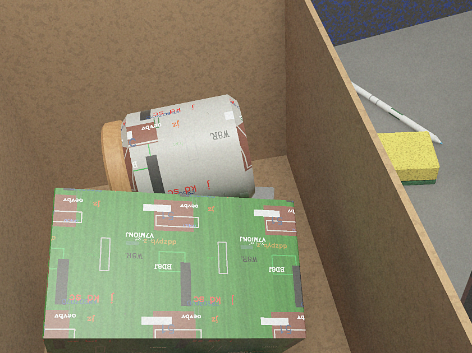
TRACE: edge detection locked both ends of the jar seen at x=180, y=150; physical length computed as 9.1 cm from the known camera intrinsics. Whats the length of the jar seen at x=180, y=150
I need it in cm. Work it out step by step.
Real span = 9.1 cm, as given
So the length is 9.1 cm.
